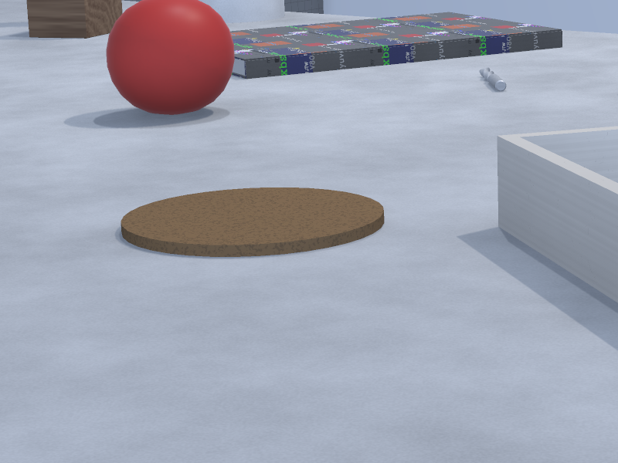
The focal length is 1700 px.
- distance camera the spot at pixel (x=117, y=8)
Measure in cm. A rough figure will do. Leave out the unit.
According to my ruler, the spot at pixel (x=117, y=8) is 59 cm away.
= 59
